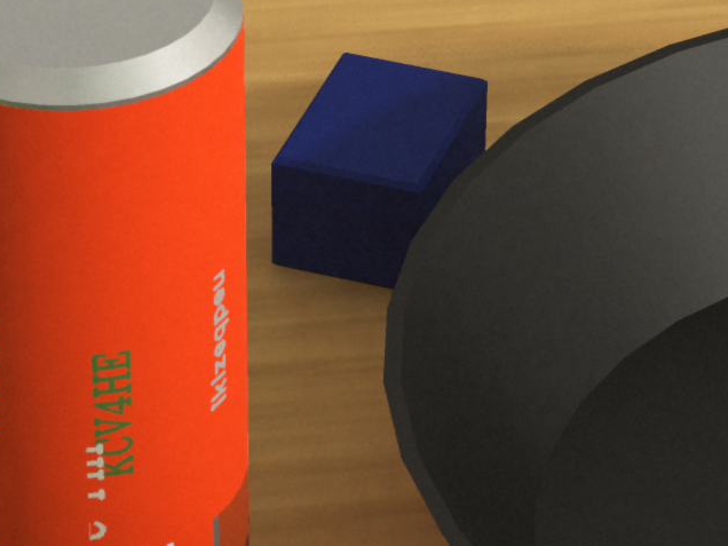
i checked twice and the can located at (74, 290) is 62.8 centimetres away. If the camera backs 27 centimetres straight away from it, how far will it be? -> 89.8 centimetres.
